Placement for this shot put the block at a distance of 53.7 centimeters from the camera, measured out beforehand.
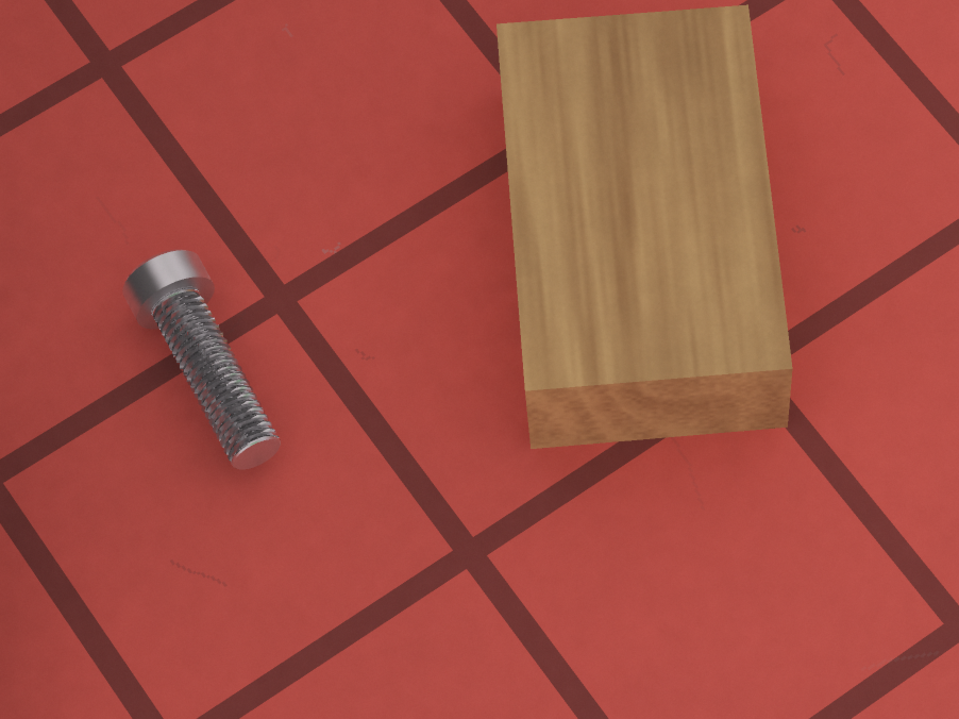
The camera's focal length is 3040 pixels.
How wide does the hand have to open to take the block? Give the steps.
Depth = 53.7 cm (as stated)
Edges: (513, 236), (773, 215)
Size in pixels = sqrt((773 - 513)^2 + (236 - 215)^2) = 261 px
True size = depth * size in pixels / focal length = 53.7 * 261 / 3040 = 4.6 cm
